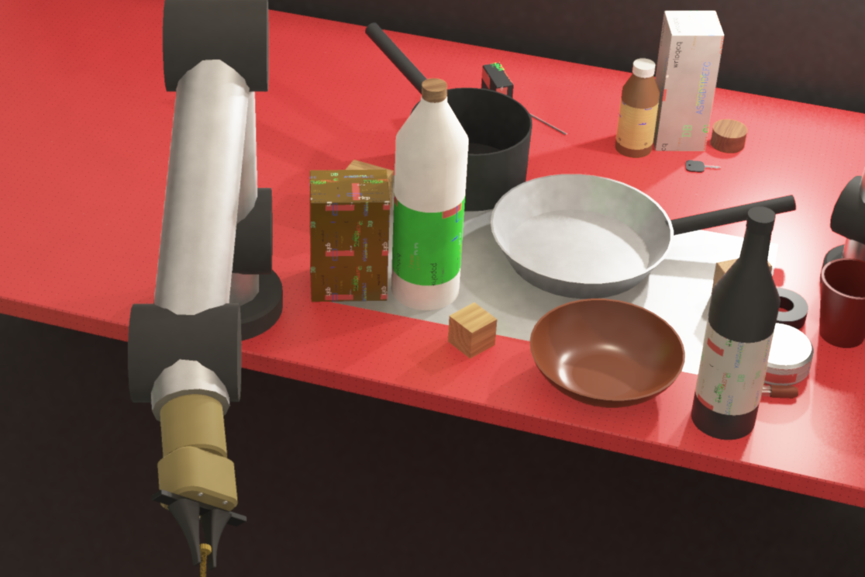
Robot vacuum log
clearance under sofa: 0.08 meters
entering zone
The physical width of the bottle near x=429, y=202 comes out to 0.09 meters.
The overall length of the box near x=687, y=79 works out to 0.2 meters.
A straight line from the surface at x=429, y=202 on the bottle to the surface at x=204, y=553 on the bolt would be 0.57 meters long.
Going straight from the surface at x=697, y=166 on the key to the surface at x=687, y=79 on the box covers 0.13 meters.
